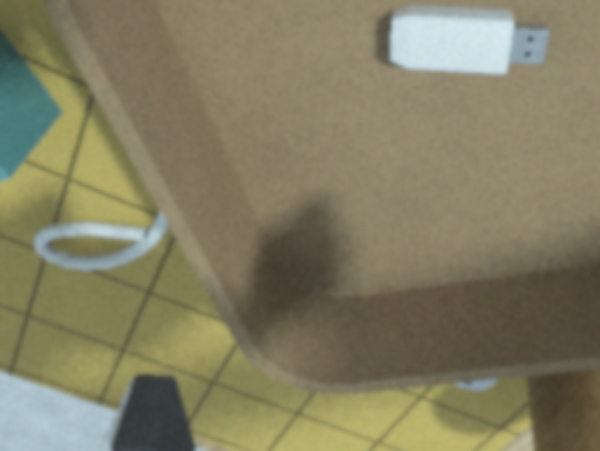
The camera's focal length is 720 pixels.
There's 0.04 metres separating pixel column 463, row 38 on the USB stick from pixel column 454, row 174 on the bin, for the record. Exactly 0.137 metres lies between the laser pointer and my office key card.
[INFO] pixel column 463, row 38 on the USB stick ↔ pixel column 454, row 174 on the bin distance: 0.04 metres
